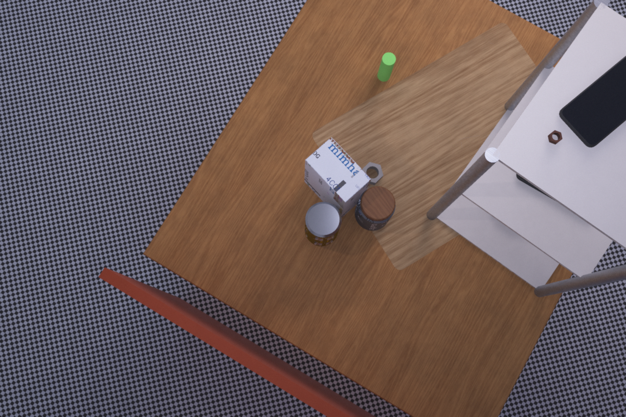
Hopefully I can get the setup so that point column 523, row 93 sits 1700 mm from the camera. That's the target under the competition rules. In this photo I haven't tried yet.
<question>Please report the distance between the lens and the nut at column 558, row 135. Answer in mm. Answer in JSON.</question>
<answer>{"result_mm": 977}</answer>
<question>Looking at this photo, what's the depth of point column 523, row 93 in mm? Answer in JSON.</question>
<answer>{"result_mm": 1364}</answer>
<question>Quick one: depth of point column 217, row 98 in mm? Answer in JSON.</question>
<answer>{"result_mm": 2171}</answer>
